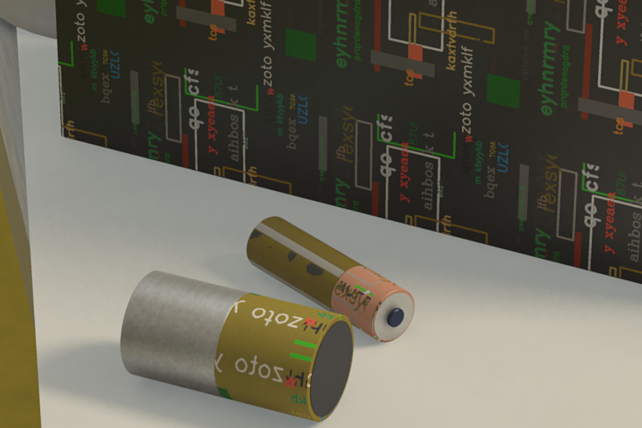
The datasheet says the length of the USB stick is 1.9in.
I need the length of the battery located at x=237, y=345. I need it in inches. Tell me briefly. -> Estimated 2.2in.
